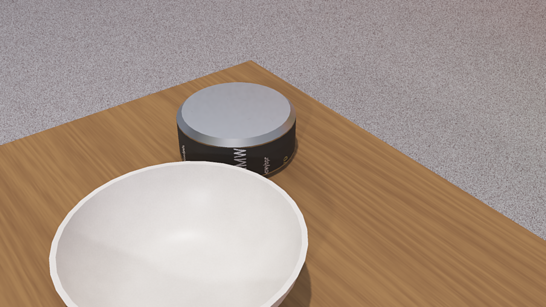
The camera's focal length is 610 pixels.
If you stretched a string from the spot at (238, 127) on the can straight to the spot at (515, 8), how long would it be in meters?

2.162 m

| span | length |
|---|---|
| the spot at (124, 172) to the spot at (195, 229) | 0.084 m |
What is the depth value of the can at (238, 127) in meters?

0.384 m

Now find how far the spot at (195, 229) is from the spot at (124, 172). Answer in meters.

0.084 m

